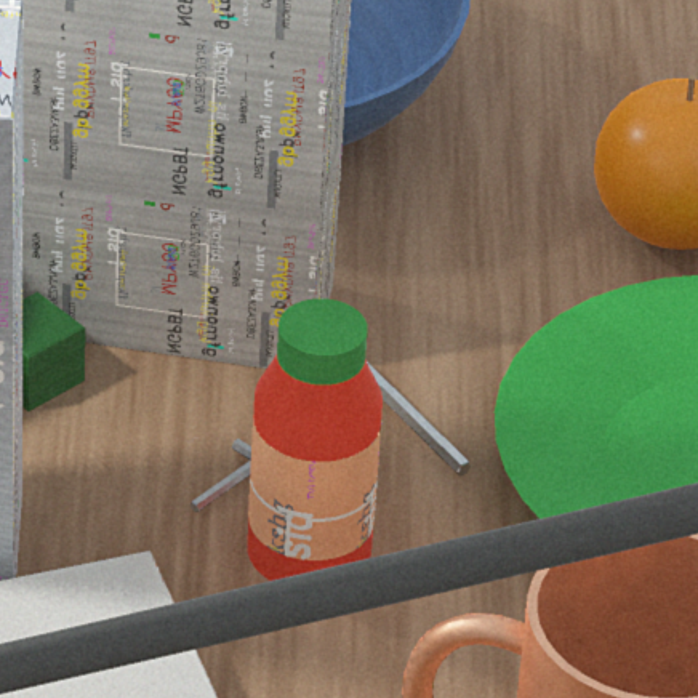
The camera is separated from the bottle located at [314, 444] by 1.4 metres.
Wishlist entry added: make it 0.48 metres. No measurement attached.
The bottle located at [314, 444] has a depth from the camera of 1.4 metres.
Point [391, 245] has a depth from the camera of 1.59 metres.
